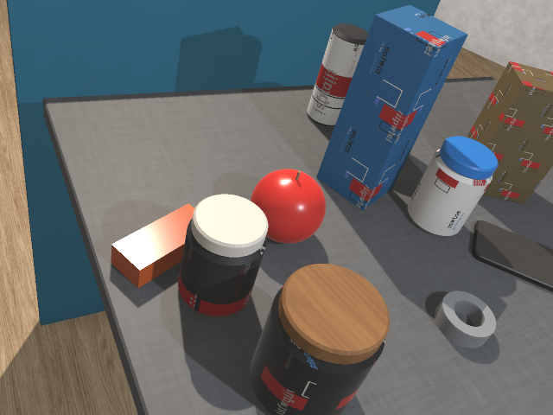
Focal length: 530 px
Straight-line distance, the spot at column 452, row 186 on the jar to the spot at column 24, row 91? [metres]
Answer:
approx. 0.69 m
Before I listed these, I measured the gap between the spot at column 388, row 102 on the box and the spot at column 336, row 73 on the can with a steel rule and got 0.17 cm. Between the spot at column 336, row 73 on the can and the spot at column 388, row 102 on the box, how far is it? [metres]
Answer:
It looks closer to 0.17 m, so I'd double-check that 0.17 cm.
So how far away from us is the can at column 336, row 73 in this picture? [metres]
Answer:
approx. 0.7 m
